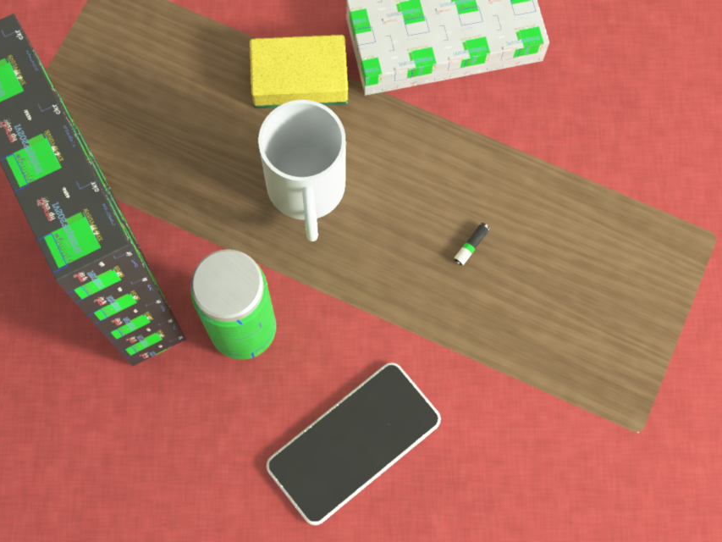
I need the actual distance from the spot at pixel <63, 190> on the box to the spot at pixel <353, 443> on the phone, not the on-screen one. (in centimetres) ~36.5 cm
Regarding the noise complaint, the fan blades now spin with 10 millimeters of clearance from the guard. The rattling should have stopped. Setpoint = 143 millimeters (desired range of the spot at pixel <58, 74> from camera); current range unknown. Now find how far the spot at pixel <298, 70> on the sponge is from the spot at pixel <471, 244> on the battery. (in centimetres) ~23 cm
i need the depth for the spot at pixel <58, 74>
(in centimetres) ~108.6 cm
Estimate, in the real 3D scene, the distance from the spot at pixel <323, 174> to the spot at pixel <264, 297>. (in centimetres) ~12.8 cm
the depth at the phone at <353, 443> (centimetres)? ~98.4 cm
